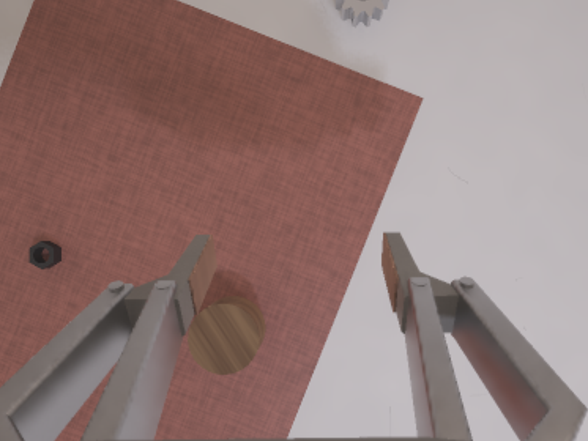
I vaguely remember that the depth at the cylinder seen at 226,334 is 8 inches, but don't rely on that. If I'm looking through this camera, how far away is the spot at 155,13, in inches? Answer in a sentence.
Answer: Seen from the camera, the spot at 155,13 lies at a depth of 11 inches.
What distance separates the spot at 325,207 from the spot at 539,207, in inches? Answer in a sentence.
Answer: The 3D distance between the spot at 325,207 and the spot at 539,207 comes to 6 inches.
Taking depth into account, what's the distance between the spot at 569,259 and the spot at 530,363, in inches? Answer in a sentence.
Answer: As the crow flies, the spot at 569,259 to the spot at 530,363 is 8 inches.
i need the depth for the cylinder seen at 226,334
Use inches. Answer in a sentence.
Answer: Measured from the camera, the cylinder seen at 226,334 is 10 inches away.
